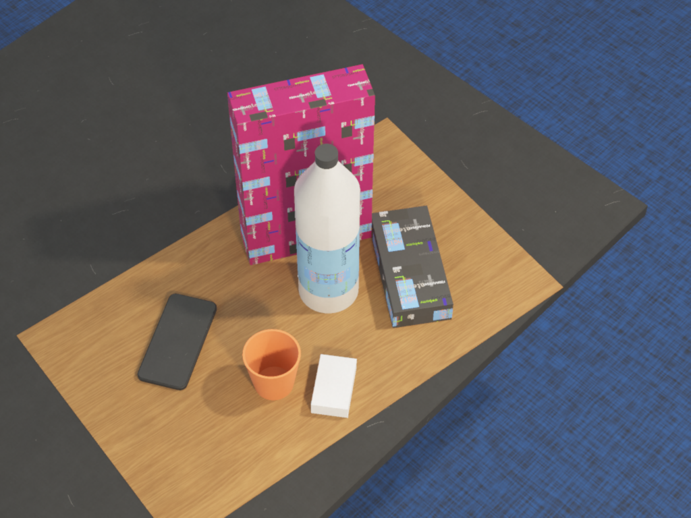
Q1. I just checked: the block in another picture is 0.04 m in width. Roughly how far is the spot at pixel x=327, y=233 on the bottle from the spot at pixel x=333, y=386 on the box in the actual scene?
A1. 0.22 m

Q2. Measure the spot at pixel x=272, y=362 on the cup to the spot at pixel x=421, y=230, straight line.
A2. 0.3 m

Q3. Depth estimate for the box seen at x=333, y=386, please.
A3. 2 m

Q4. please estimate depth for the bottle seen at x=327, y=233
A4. 1.94 m

